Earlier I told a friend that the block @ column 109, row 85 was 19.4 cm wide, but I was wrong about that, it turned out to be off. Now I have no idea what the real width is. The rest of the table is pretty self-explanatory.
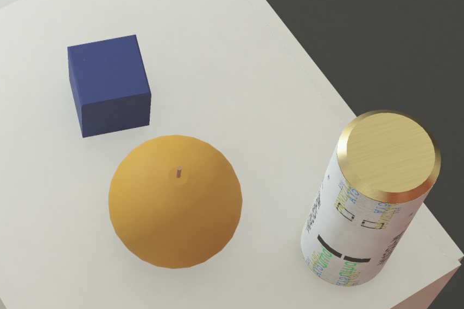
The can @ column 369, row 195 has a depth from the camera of 59.5 cm.
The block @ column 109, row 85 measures 4.6 cm across.
